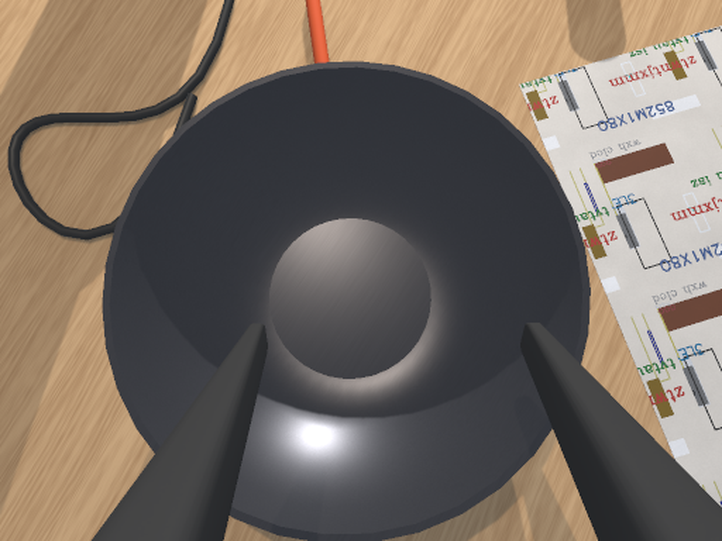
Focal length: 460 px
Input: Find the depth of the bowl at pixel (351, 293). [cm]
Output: 22.8 centimetres.
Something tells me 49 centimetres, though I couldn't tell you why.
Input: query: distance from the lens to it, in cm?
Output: 22.8 centimetres.
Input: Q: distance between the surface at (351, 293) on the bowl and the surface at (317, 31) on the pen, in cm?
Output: 14.8 centimetres.
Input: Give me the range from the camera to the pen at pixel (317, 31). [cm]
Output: 25.4 centimetres.
